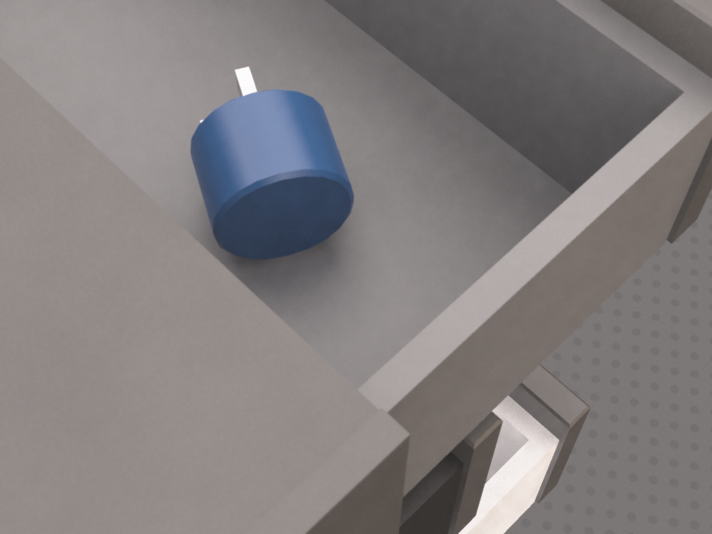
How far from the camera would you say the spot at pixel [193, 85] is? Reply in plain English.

Somewhere near 14.9 inches.

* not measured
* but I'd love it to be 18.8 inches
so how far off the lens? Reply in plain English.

Roughly 14.9 inches.

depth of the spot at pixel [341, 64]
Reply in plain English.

The spot at pixel [341, 64] sits about 15 inches away.

